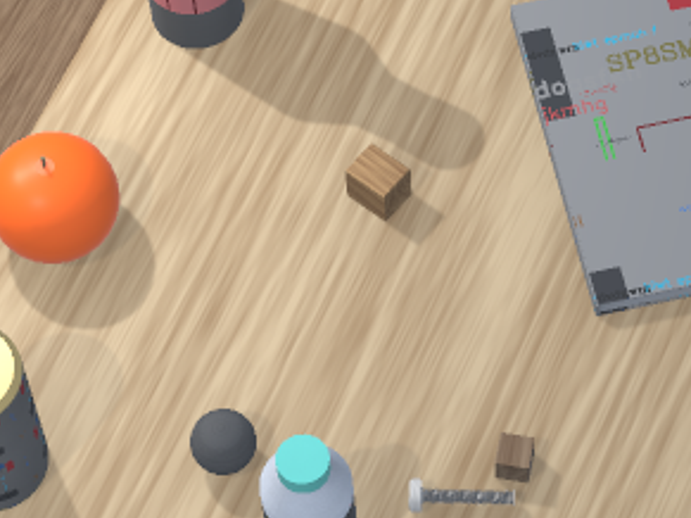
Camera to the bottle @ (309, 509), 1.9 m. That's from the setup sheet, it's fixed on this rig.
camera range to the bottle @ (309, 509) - 1.9 m
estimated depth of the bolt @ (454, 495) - 1.99 m
